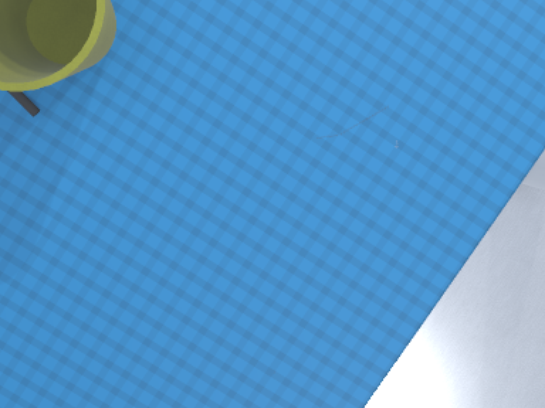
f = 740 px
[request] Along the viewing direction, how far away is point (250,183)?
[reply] The camera is 0.375 m from point (250,183).
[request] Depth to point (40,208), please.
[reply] About 0.369 m.
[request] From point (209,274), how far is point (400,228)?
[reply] approx 0.101 m
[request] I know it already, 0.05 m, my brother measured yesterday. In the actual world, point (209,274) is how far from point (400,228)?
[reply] 0.05 m
